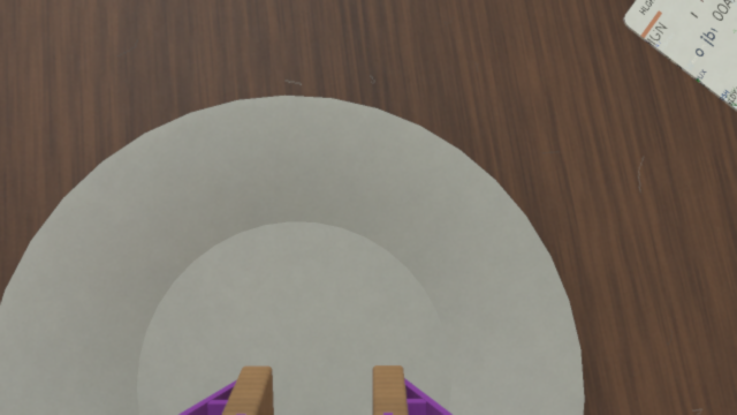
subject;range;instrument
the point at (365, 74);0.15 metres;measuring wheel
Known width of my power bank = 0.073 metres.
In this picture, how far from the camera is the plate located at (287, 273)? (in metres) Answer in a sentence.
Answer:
The depth is 0.134 metres.
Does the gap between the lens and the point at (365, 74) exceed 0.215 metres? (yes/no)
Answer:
no
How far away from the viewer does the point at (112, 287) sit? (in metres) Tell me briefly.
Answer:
0.124 metres.
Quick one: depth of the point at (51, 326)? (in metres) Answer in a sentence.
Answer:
It's 0.119 metres away.
